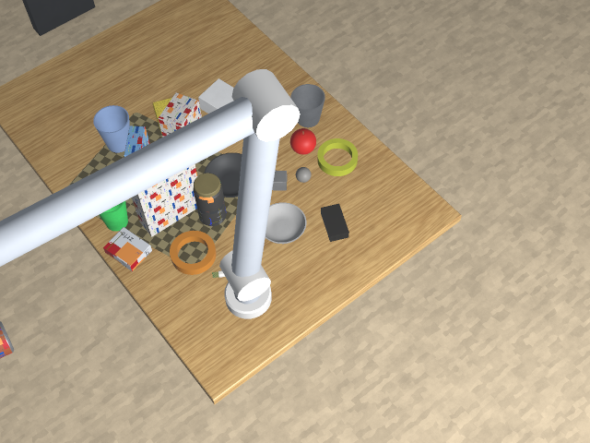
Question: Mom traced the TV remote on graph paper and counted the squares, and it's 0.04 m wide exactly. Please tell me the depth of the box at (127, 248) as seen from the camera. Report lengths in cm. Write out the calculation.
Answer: True span ≈ 9.5 cm
Edge pixels: (112, 238), (143, 260)
Span in pixels = √((143 - 112)² + (260 - 238)²) = 38 px
Focal length ≈ 810 px
Distance from the camera = focal length · true span / span in pixels = 810 · 9.5 / 38 = 202.5 cm
